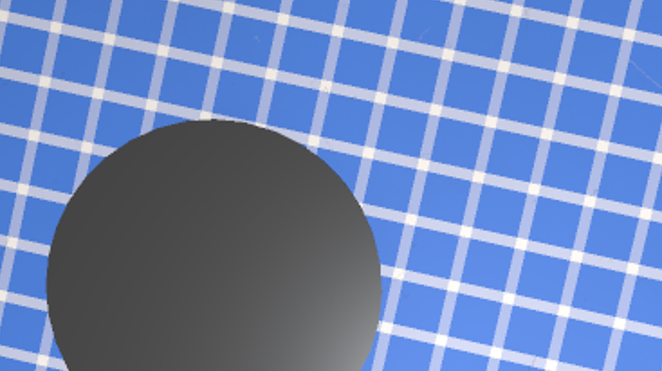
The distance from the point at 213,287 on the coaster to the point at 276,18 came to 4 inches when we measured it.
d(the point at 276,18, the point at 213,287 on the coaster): 4 inches
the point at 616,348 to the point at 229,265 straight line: 6 inches
